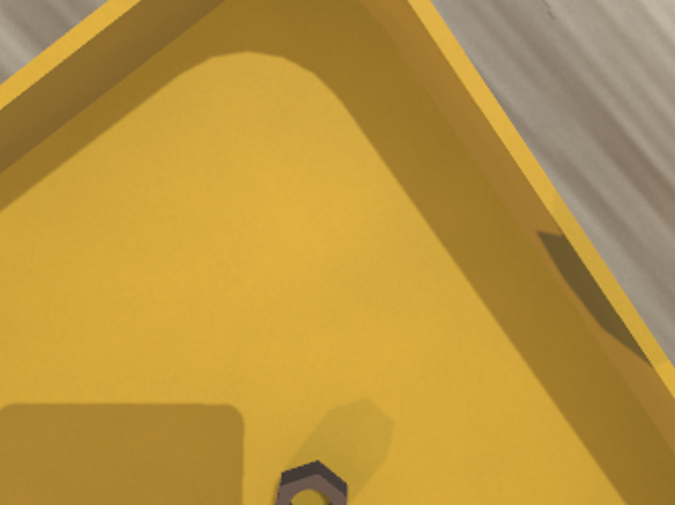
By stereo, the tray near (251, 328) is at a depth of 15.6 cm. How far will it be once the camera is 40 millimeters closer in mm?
116
